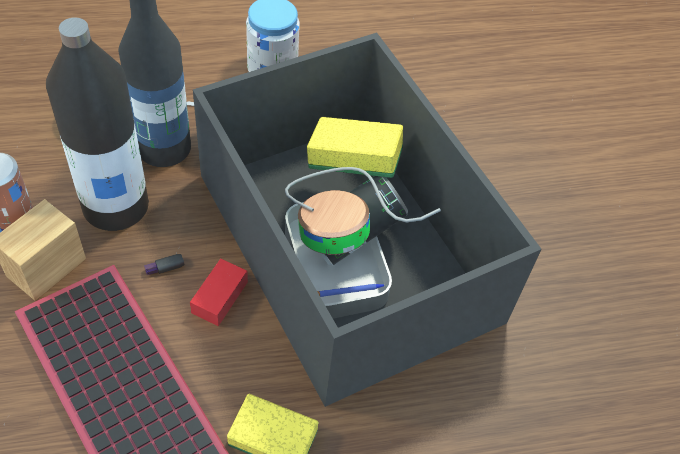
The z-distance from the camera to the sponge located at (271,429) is 38 inches.
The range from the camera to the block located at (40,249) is 40 inches.
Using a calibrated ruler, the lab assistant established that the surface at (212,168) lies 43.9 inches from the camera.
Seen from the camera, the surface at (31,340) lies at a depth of 40.2 inches.
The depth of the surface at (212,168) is 43.9 inches.
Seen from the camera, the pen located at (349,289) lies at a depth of 42.1 inches.
